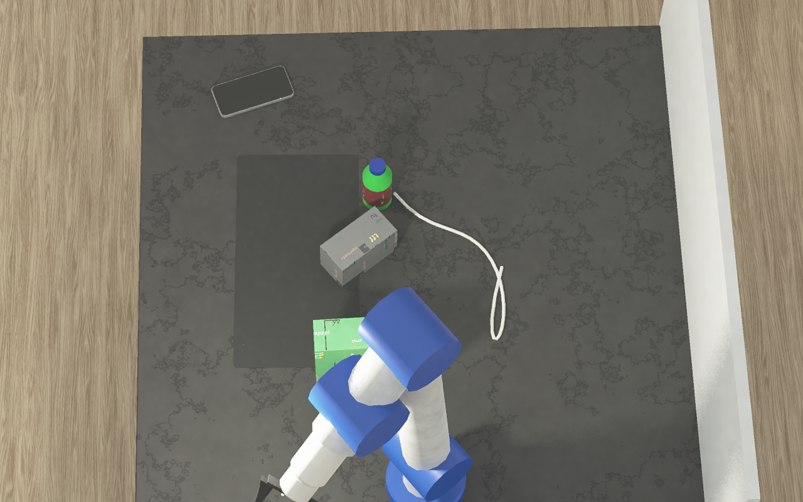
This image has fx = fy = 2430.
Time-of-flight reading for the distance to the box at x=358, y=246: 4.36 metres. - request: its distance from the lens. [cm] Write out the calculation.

Depth = 436.0 cm (from the question)
There's nothing to calculate: the depth is 436.0 cm.
